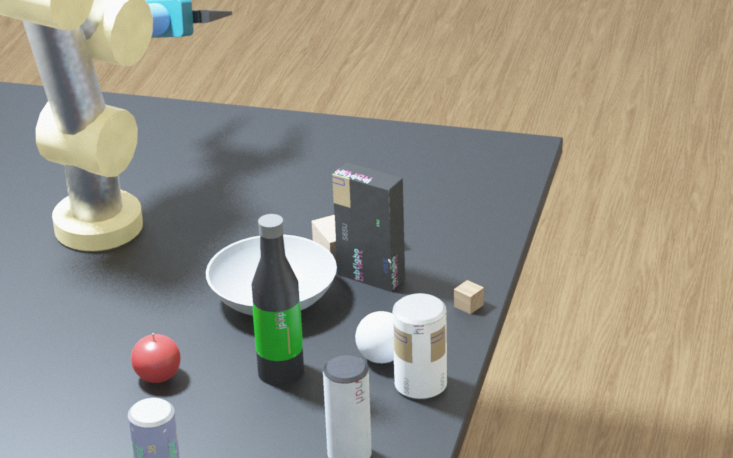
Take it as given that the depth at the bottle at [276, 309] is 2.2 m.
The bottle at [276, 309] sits 2.2 m from the camera.
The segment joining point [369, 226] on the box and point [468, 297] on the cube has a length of 0.16 m.
